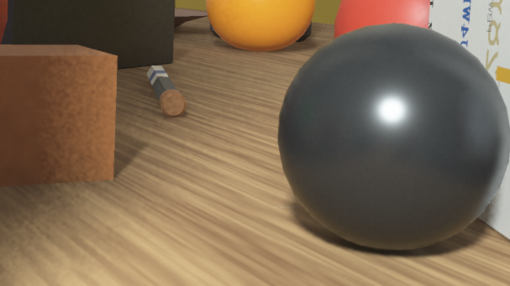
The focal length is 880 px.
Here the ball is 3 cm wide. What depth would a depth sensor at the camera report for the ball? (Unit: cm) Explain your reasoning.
Actual size ≈ 3.0 cm (given)
Edge pixels: (279, 155), (507, 117)
Size in the image = √((507 - 279)² + (155 - 117)²) = 231 px
Depth = focal length × actual size / size in the image = 880 × 3.0 / 231 = 11.4 cm
